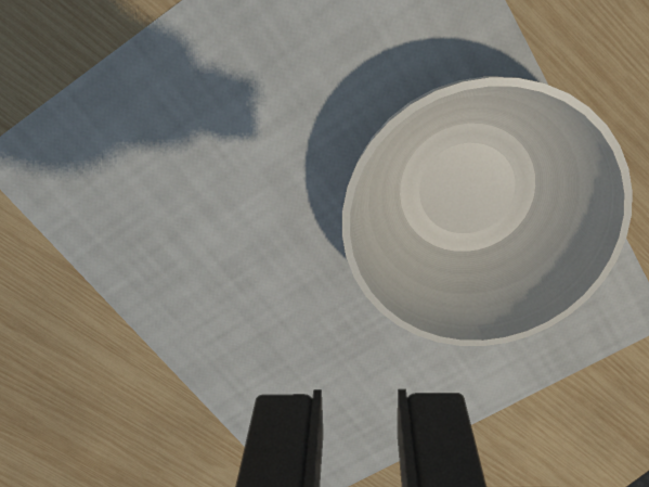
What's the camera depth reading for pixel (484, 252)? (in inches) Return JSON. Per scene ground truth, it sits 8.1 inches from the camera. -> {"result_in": 8.1}
